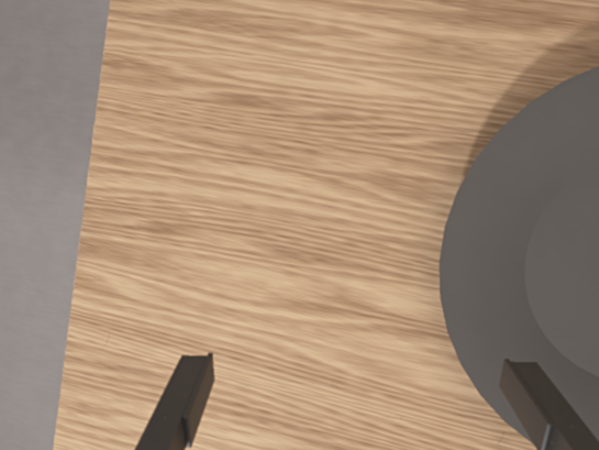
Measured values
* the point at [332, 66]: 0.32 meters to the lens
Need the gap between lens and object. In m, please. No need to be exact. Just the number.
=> 0.32
